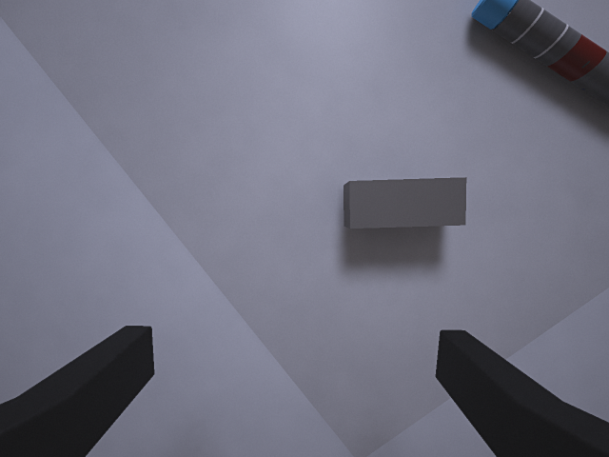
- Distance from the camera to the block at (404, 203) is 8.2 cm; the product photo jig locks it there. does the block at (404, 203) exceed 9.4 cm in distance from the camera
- no
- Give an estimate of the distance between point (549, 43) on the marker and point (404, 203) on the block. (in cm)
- ~7.6 cm
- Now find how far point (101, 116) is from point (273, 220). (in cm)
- ~7.9 cm
